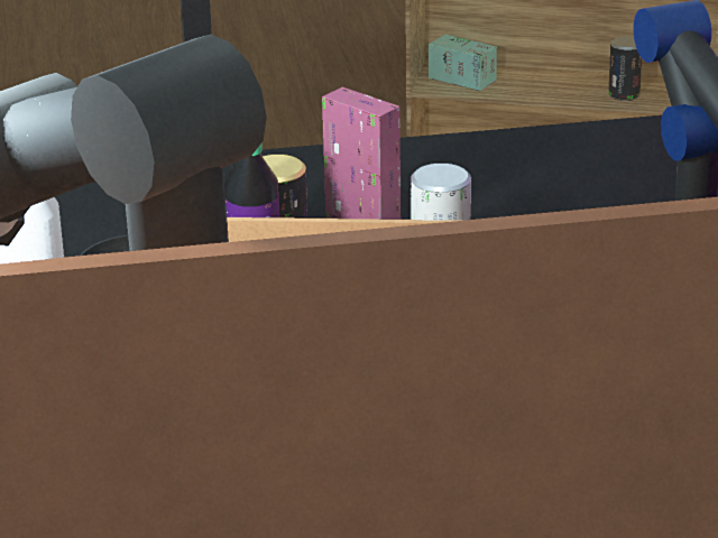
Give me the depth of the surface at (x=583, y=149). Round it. Looks like 280 cm.
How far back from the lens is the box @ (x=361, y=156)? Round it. 252 cm, roughly.
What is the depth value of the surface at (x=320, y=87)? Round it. About 512 cm from the camera.
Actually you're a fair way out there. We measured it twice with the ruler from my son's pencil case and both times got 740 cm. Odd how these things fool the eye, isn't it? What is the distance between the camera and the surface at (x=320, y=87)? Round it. Based on your figure, 740 cm.
